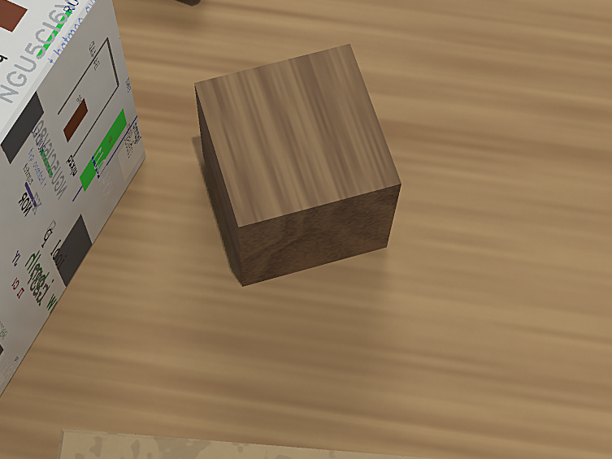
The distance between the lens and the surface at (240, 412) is 0.252 m.
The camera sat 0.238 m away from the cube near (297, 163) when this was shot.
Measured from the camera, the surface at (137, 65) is 0.284 m away.
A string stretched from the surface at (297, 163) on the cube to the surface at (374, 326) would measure 0.044 m.
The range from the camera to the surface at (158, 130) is 0.277 m.
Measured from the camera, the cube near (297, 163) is 0.238 m away.
